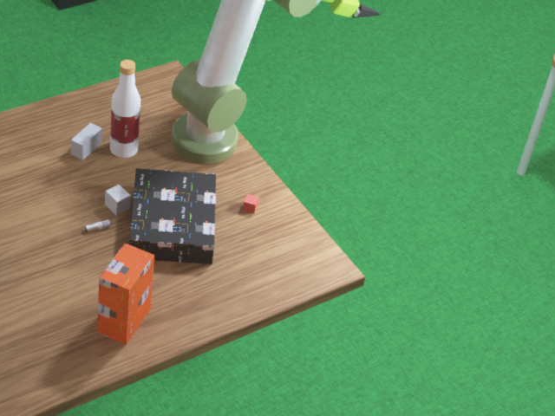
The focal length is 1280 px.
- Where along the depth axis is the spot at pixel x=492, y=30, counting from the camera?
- around 4.6 meters
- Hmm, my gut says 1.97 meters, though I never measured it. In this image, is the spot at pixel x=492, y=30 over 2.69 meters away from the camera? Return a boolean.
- true
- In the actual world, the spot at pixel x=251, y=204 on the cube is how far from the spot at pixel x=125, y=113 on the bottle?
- around 0.32 meters
